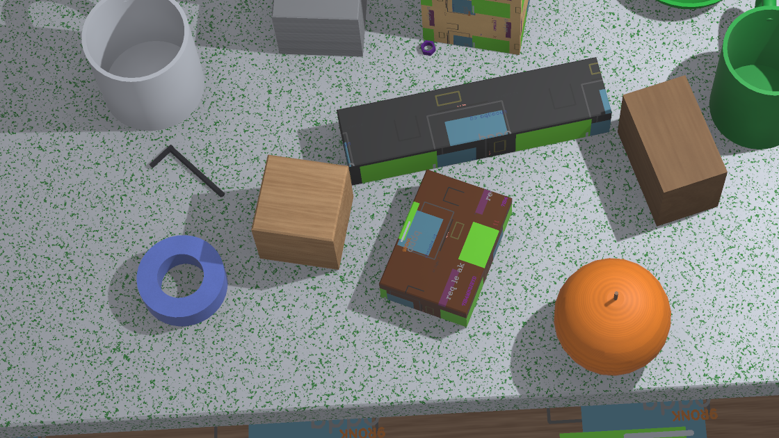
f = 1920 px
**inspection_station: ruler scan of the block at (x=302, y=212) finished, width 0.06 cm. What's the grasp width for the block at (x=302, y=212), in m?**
I think there's been a mix-up: it looks like 0.06 metres, not 0.06 cm.

